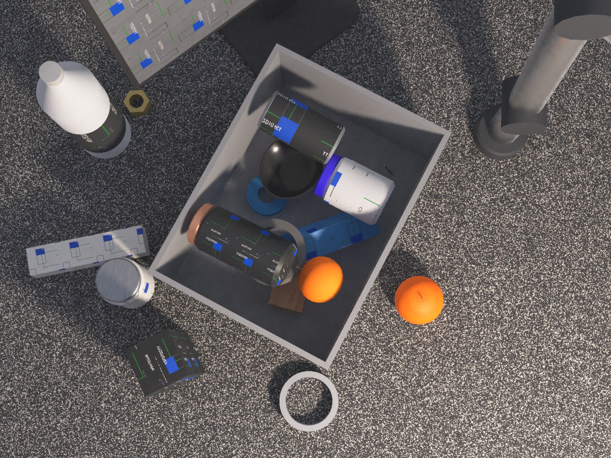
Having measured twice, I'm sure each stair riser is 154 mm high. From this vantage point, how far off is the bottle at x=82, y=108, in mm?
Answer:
1172
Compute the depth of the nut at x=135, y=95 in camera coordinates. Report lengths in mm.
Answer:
1411
